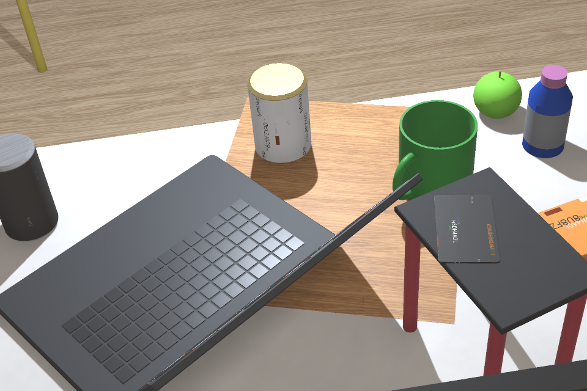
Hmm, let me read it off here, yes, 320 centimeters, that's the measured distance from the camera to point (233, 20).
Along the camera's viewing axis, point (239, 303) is 112.7 centimeters out.
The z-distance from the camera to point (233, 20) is 320 centimeters.
